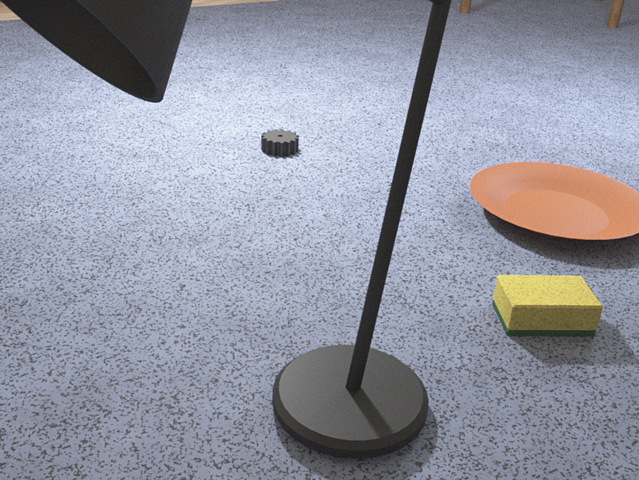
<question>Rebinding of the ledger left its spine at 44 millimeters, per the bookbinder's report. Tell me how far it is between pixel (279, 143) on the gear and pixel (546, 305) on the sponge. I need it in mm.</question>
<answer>A string stretched from pixel (279, 143) on the gear to pixel (546, 305) on the sponge would measure 485 millimeters.</answer>
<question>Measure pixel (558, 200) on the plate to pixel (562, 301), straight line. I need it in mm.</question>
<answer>In the real scene, pixel (558, 200) on the plate and pixel (562, 301) are separated by 300 millimeters, point to point.</answer>
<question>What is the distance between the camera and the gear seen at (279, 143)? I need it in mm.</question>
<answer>The z-distance from the camera to the gear seen at (279, 143) is 1032 millimeters.</answer>
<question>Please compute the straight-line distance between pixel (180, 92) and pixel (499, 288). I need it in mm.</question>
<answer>Straight-line distance, pixel (180, 92) to pixel (499, 288): 755 millimeters.</answer>
